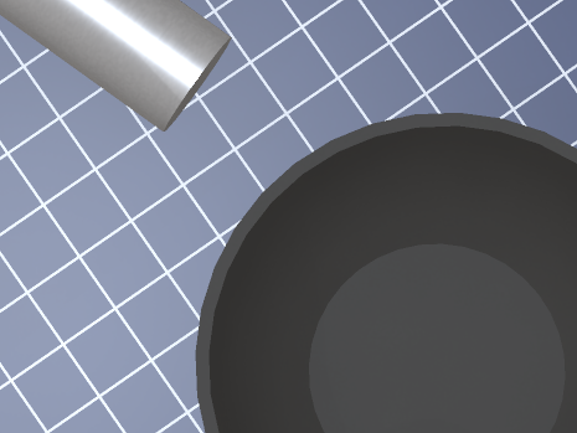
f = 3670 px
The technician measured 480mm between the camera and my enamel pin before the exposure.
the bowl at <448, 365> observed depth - 849mm.
